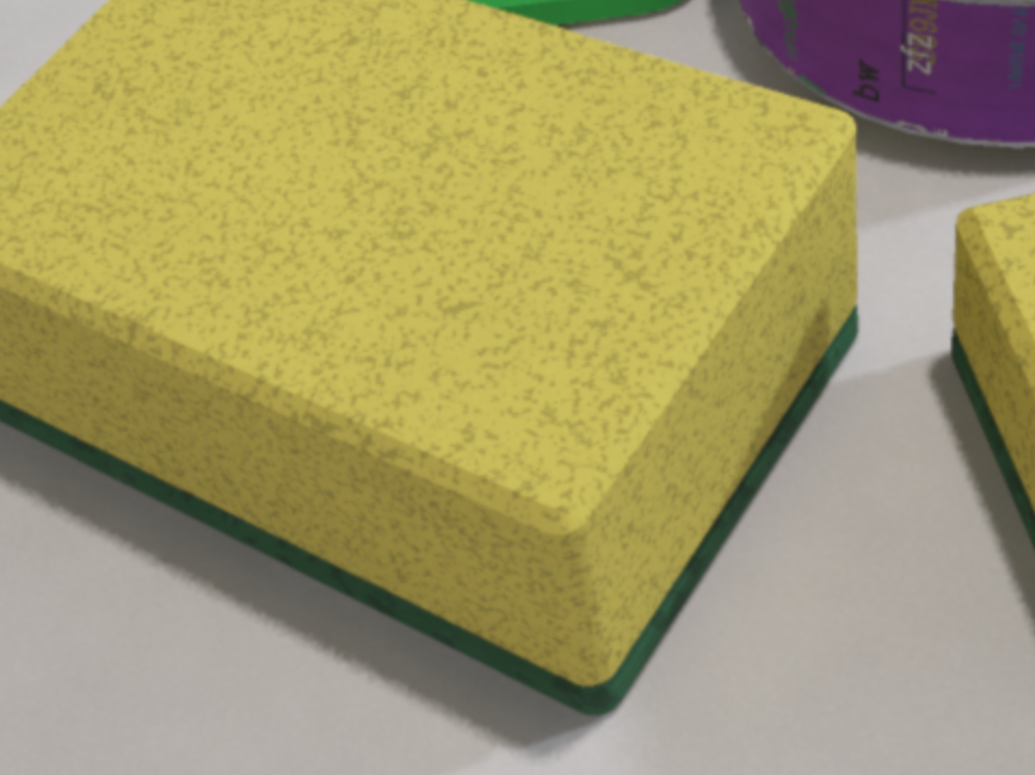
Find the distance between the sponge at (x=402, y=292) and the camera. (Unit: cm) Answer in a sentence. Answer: The range from the camera to the sponge at (x=402, y=292) is 23.4cm.
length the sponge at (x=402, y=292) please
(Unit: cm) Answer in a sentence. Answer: Along its longest axis, the sponge at (x=402, y=292) measures 11.2cm.
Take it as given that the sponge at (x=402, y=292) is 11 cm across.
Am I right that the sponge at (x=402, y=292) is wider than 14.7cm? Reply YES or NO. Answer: NO.
